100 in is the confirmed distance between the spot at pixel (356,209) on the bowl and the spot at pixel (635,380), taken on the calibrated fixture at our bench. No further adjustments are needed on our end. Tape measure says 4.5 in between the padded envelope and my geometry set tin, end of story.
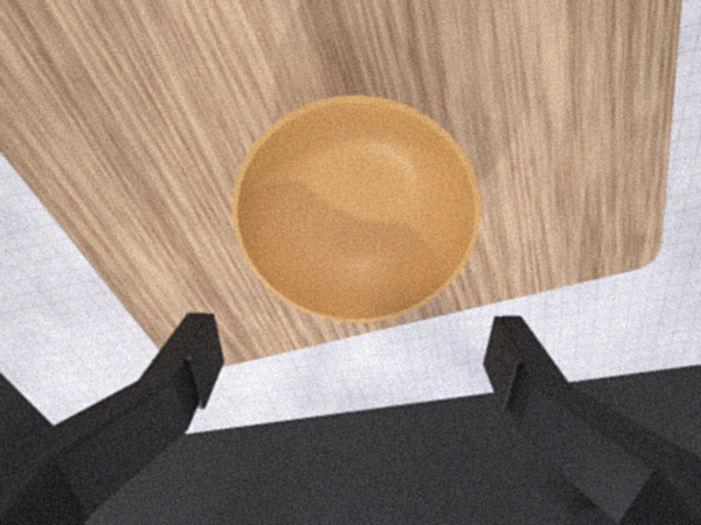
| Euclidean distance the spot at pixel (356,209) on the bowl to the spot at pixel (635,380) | 100 in |
